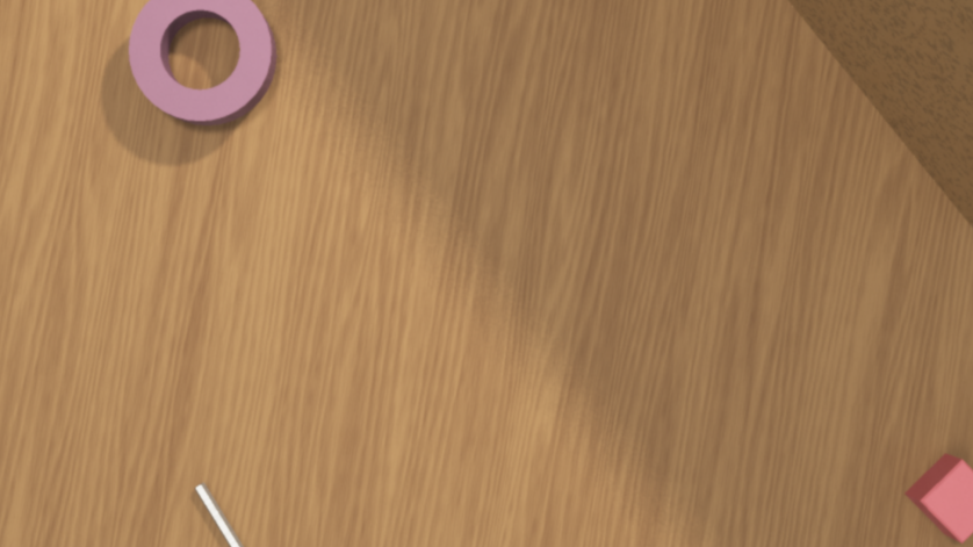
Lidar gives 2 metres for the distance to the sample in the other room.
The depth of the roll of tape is 0.626 metres.
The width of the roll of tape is 0.059 metres.
